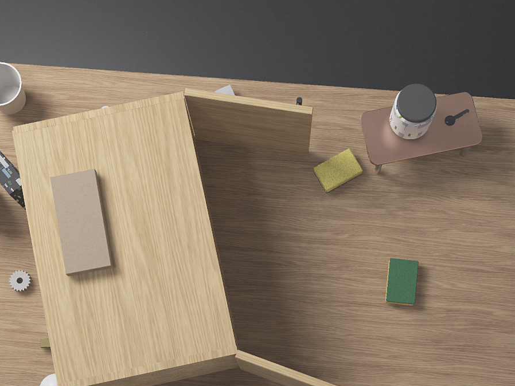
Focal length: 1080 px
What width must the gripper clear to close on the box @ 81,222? It measures about 0.08 meters.
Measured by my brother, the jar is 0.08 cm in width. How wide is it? It looks closer to 0.08 meters, so I'd double-check that 0.08 cm.
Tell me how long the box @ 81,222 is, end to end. Somewhere around 0.18 meters.
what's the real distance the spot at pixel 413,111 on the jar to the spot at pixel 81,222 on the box Roughly 0.65 meters in a straight line.
